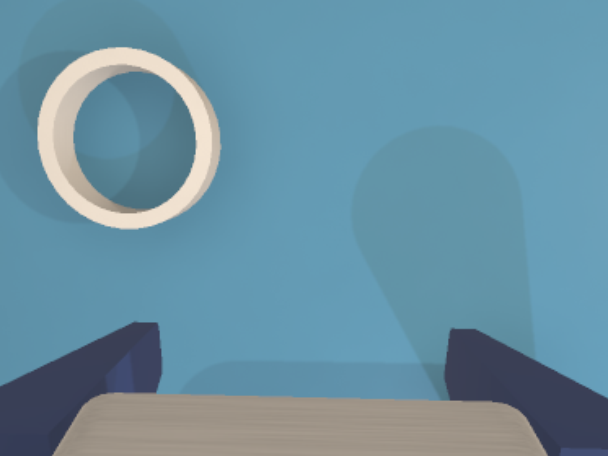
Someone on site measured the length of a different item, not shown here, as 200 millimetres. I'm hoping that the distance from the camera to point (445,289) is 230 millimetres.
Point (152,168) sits 311 millimetres from the camera.
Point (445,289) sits 315 millimetres from the camera.
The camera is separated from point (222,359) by 324 millimetres.
